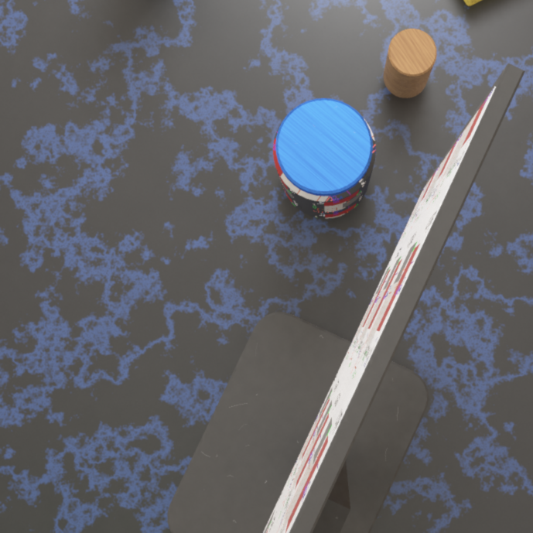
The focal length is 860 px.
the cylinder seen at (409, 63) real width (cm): 3.9
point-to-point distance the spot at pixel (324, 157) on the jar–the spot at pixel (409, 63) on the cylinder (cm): 13.3
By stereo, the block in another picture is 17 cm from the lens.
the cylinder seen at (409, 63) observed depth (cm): 72.3
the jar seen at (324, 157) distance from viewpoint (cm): 64.9
